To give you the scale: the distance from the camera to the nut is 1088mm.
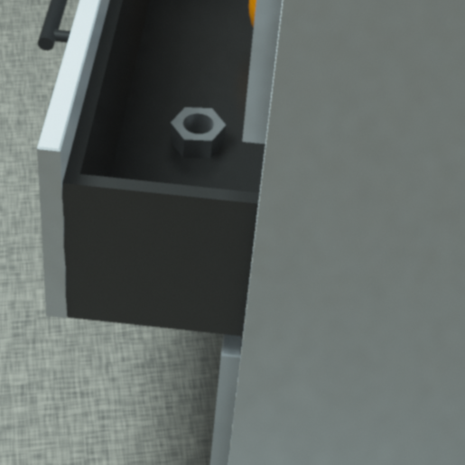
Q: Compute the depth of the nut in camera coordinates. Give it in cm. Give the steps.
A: Distance from the camera = 108.8 cm (from the question)
There's nothing to calculate: the depth is 108.8 cm.
